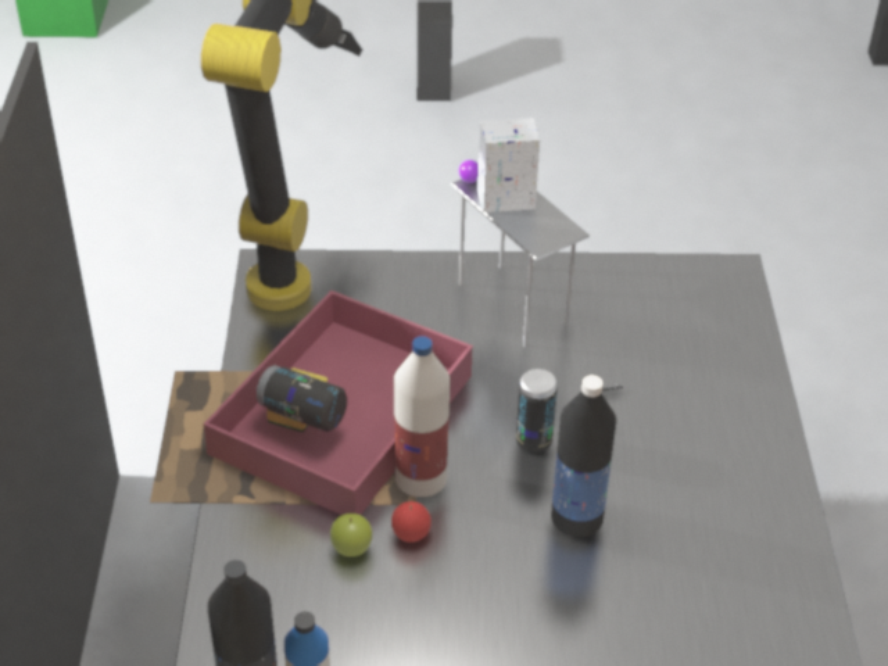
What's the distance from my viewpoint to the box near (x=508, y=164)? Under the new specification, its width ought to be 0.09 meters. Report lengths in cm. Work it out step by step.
Physical size ≈ 10.4 cm
Opposite edges: (478, 163), (537, 166)
Apparent size = √((537 − 478)² + (166 − 163)²) = 59 px
Focal length ≈ 1510 px
Distance = focal length × physical size ÷ apparent size = 1510 × 10.4 ÷ 59 = 266.2 cm
